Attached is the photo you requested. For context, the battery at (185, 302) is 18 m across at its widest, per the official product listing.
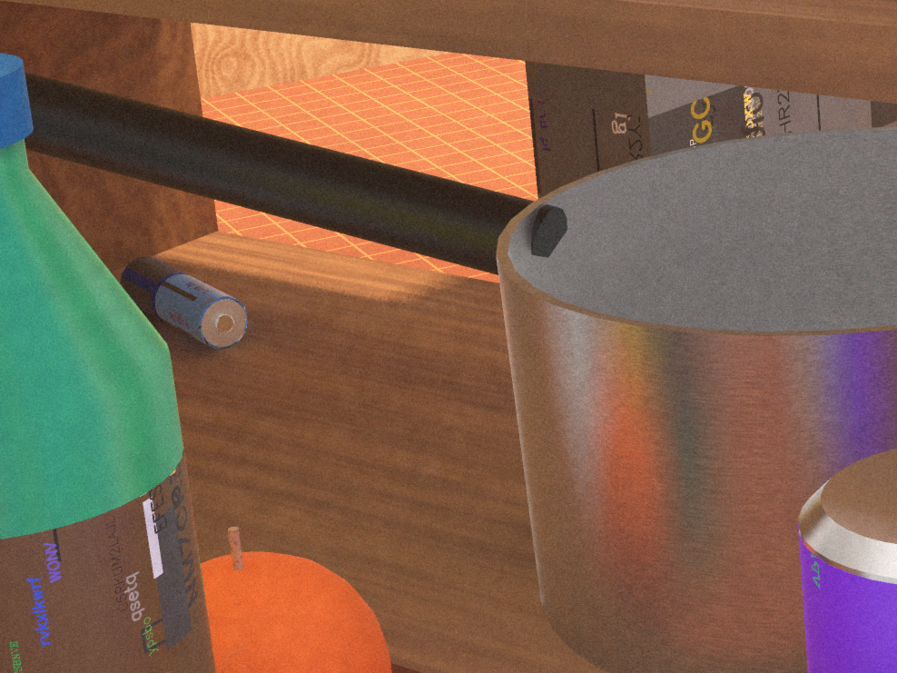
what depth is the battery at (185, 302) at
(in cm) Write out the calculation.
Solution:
18 m can't be right, so I'll go by the picture.
Physical size ≈ 1.8 cm
Edge pixels: (172, 325), (195, 279)
Size in pixels = √((195 − 172)² + (325 − 279)²) = 51 px
Focal length ≈ 2720 px
Depth = focal length × physical size ÷ size in pixels = 2720 × 1.8 ÷ 51 = 96.0 cm
